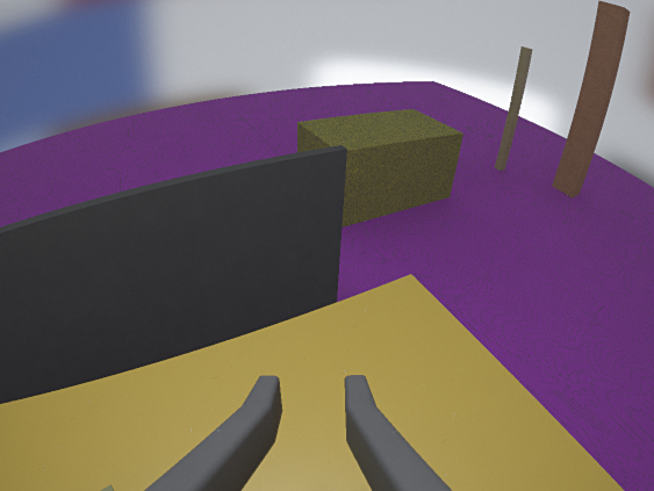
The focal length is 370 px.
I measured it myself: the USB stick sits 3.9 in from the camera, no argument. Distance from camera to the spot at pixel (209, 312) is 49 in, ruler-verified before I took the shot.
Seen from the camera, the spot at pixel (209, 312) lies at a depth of 49 in.
